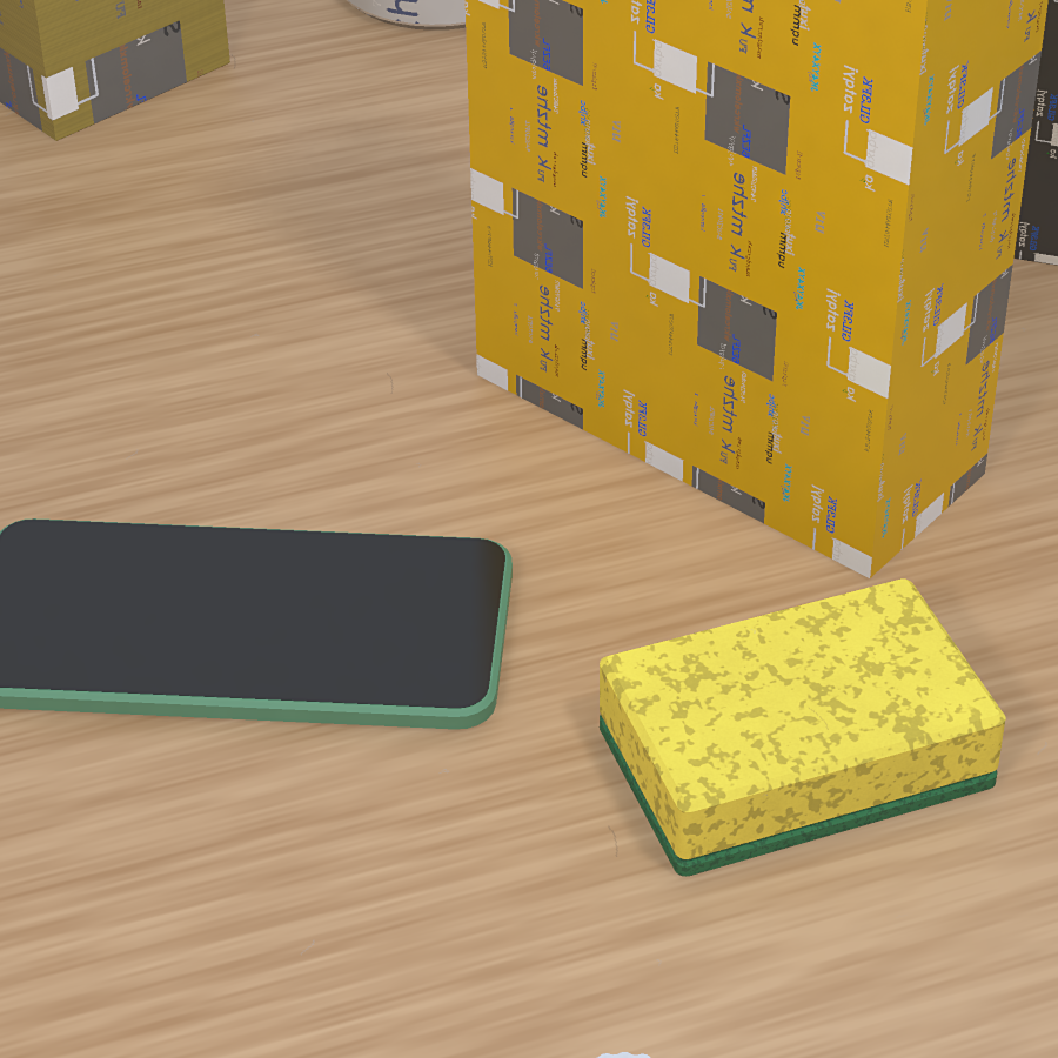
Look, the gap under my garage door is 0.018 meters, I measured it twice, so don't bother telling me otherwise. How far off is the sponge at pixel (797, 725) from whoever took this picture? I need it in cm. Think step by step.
True span ≈ 6.7 cm
Edges: (770, 613), (834, 833)
Span in the image = √((834 - 770)² + (833 - 613)²) = 229 px
Focal length ≈ 2610 px
Distance from the camera = focal length · true span / span in the image = 2610 · 6.7 / 229 = 76.4 cm
